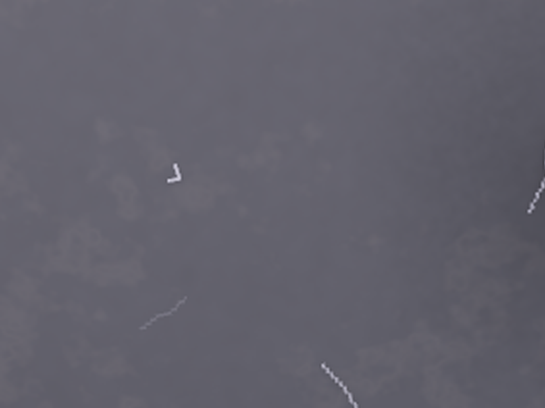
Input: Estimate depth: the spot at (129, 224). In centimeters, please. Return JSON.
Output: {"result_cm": 16.5}
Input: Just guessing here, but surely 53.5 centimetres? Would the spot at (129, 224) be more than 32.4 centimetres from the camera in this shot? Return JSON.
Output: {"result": false}
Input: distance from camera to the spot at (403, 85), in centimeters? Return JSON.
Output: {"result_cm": 15.5}
